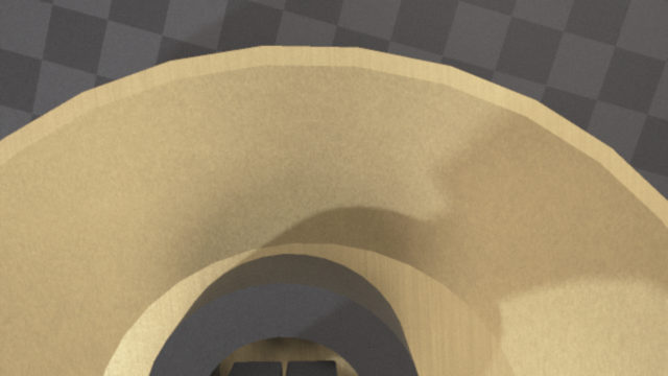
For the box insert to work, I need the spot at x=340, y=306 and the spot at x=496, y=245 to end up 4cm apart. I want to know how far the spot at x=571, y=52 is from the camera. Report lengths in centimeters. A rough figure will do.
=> The distance between the lens and the spot at x=571, y=52 is 11cm.
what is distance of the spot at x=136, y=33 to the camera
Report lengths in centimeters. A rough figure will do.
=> Measured from the camera, the spot at x=136, y=33 is 10cm away.
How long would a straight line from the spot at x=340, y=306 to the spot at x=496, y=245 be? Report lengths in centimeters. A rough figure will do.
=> The vector from the spot at x=340, y=306 to the spot at x=496, y=245 has a length of 3cm.
